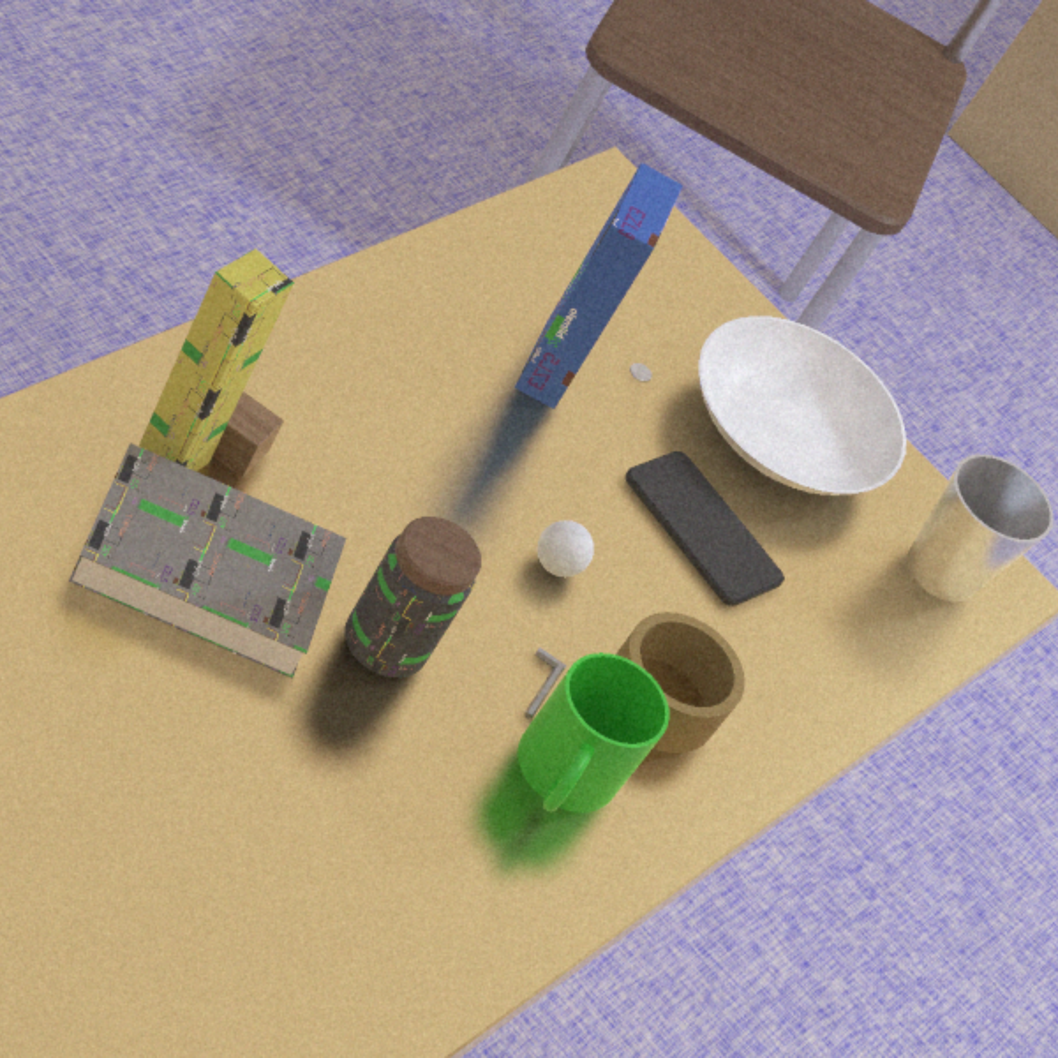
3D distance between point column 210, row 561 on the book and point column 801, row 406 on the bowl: 0.62 m.
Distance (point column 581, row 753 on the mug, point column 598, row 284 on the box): 0.41 m.
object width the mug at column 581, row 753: 0.08 m.
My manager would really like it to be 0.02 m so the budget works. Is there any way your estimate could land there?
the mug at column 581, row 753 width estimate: 0.08 m.
